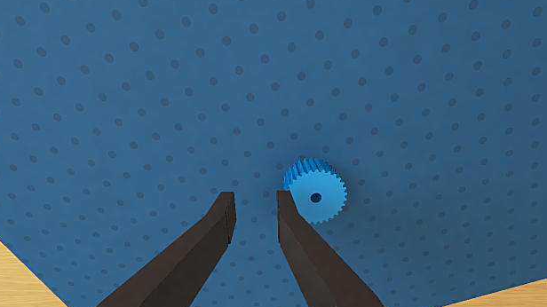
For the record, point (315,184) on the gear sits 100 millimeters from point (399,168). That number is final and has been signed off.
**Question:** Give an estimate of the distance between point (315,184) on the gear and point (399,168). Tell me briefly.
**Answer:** The stated value is 100 millimeters.

